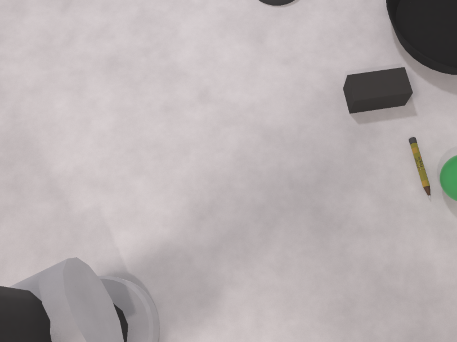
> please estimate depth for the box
roughly 58.6 centimetres
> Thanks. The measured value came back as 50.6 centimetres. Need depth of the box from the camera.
50.6 centimetres
